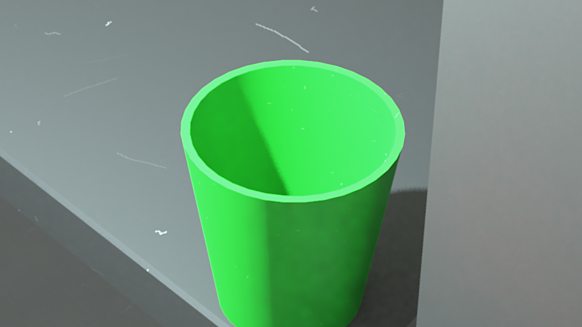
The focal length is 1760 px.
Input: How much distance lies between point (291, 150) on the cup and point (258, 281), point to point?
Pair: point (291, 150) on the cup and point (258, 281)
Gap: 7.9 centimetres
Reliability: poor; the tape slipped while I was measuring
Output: 6.5 centimetres
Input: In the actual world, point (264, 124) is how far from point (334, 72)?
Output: 3.6 centimetres
